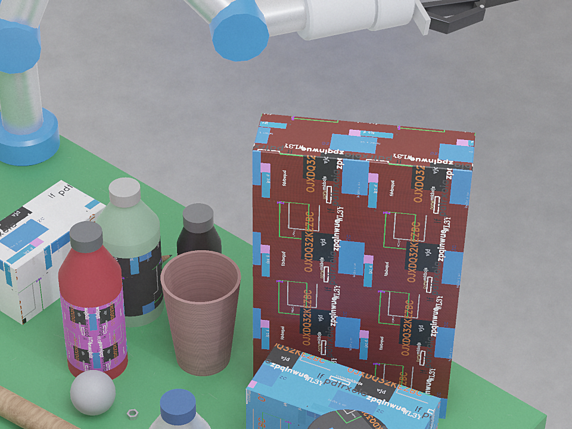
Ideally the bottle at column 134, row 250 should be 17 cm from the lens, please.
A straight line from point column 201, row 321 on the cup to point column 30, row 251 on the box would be 20 cm long.
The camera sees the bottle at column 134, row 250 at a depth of 153 cm.
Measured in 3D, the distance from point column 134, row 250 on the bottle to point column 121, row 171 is 27 cm.
